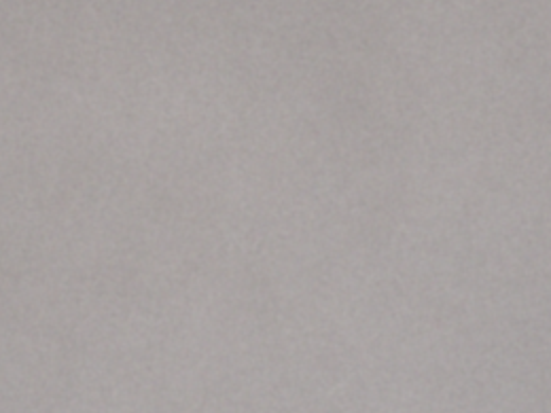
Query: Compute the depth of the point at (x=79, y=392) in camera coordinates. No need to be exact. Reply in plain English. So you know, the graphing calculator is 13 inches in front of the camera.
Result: That's 5 inches.
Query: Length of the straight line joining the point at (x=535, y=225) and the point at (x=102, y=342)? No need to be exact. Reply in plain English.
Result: roughly 3 inches
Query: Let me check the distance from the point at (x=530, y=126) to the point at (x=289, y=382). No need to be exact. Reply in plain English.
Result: 2 inches
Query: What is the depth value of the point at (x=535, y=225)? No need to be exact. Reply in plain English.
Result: Roughly 5 inches.
